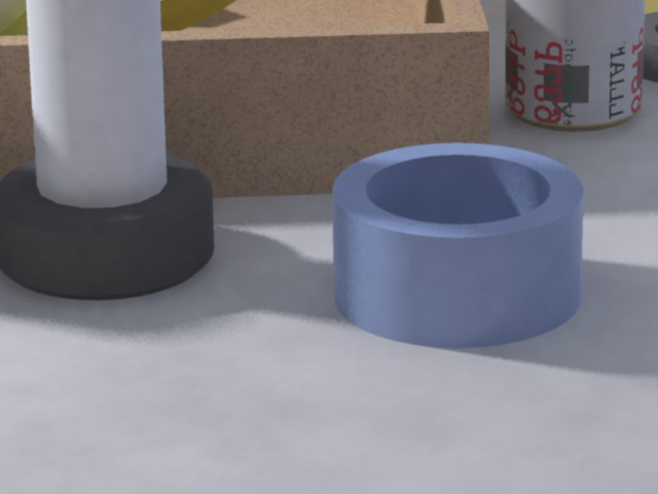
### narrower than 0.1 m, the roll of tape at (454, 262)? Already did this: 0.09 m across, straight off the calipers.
Yes.

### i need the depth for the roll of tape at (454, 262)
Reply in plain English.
The range from the camera to the roll of tape at (454, 262) is 1.08 m.

